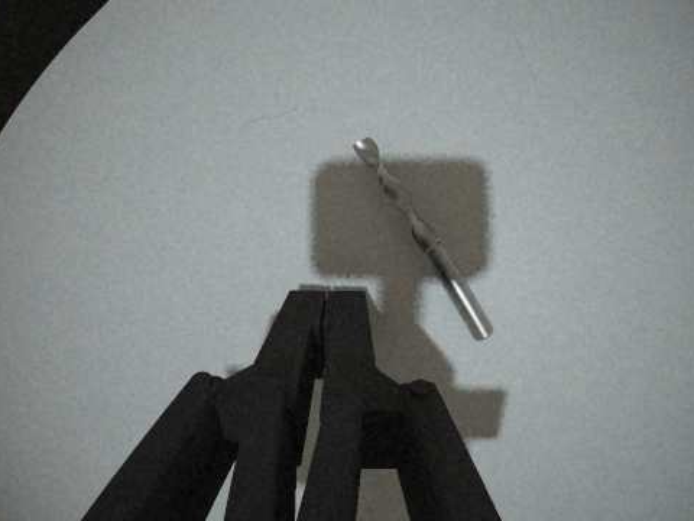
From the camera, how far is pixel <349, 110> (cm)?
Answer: 12.2 centimetres.
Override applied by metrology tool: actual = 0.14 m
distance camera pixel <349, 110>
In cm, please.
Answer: 14 centimetres.
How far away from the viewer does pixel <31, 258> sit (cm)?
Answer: 20.3 centimetres.
